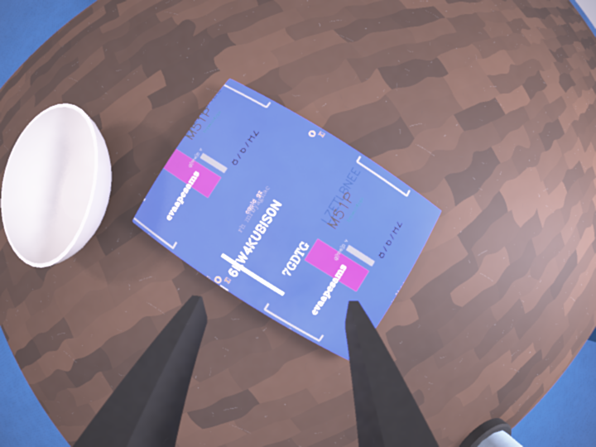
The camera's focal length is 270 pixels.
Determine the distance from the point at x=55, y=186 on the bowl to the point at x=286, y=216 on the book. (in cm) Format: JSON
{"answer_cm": 26}
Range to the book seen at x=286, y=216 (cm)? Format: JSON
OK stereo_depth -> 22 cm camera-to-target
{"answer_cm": 22}
